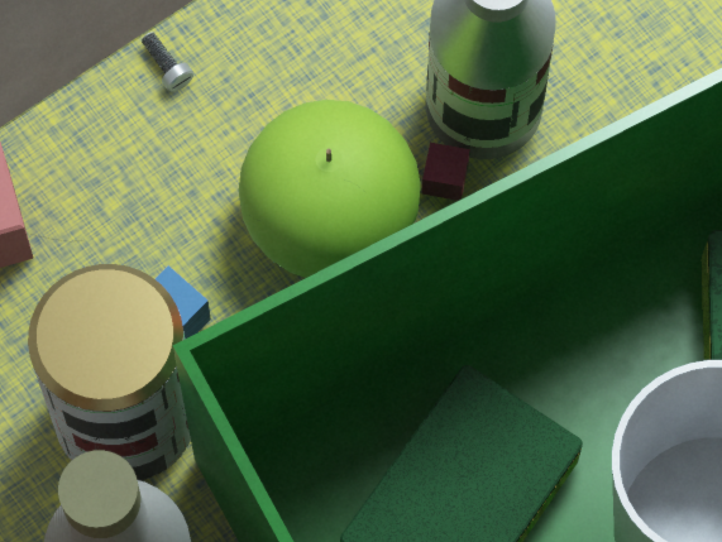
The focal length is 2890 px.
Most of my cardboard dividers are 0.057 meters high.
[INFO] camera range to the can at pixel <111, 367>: 1.23 meters
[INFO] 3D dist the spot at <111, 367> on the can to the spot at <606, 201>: 0.23 meters
